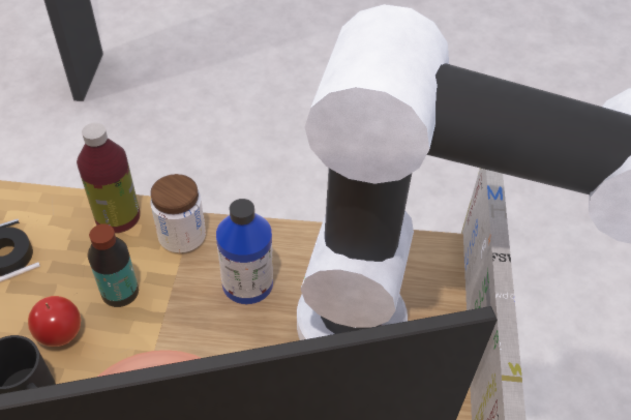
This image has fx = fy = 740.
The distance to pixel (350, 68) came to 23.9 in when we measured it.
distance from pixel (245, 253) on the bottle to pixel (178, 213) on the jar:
5 in
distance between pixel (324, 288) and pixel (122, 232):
14.8 in
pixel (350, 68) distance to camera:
23.9 in
